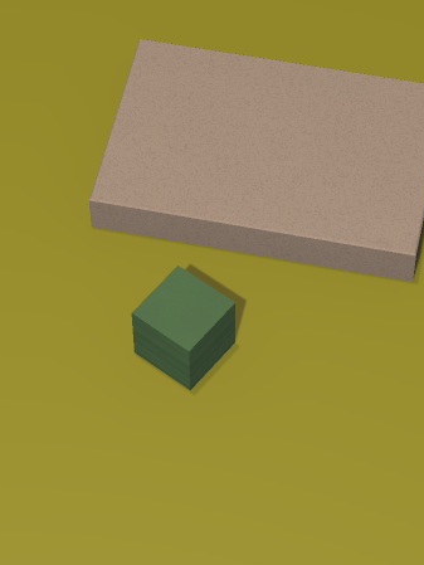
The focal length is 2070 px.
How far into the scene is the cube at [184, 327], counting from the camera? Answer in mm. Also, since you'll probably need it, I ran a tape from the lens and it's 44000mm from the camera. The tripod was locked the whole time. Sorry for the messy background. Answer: I think there's been a mix-up: it looks like 878mm, not 44000mm.
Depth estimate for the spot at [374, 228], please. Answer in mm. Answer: around 919mm
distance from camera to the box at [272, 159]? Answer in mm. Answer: around 941mm
